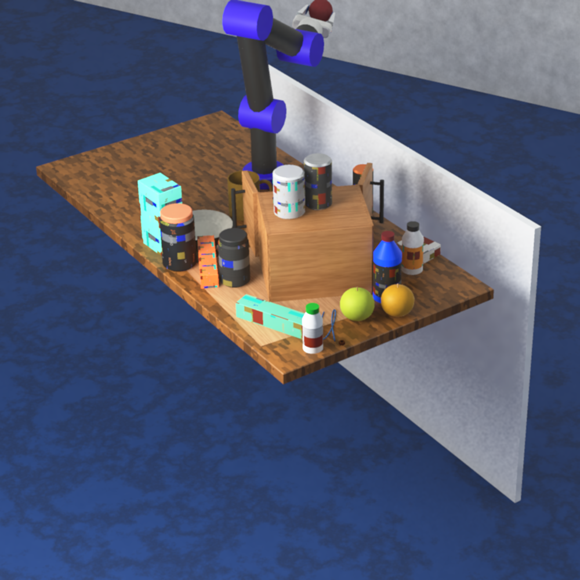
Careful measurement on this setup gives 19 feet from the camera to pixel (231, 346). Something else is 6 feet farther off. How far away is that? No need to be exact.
25 feet.

